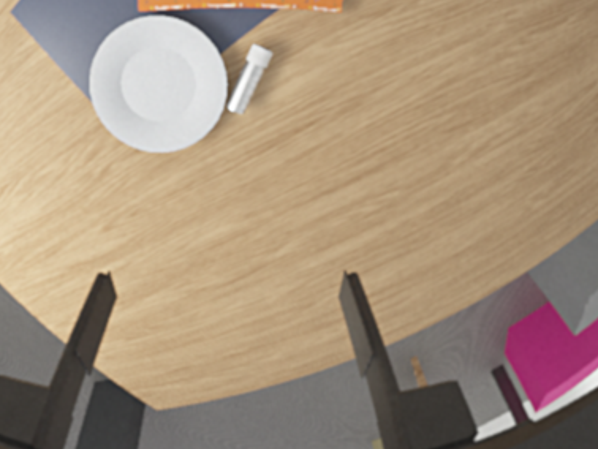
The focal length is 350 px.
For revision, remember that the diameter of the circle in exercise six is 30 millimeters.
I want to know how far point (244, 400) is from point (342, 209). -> I get 1847 millimeters.
